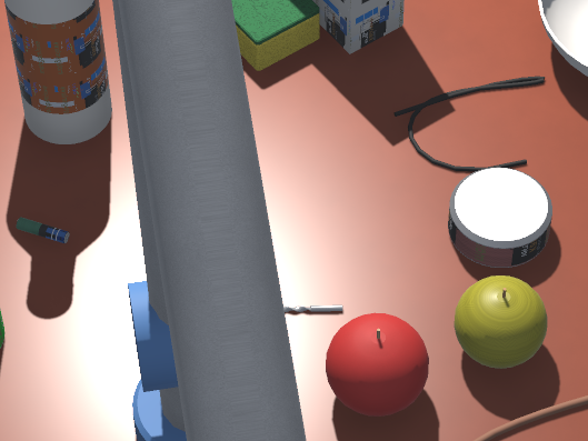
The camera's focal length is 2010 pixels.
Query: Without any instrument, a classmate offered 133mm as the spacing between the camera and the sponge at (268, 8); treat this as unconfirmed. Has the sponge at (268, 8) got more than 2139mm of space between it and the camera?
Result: No.
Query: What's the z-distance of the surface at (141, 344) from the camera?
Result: Approximately 1417mm.
